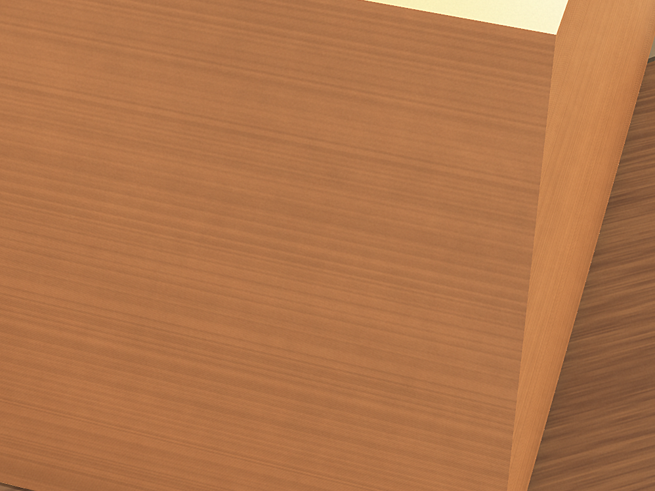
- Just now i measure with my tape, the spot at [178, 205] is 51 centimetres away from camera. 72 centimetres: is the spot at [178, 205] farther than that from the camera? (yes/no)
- no
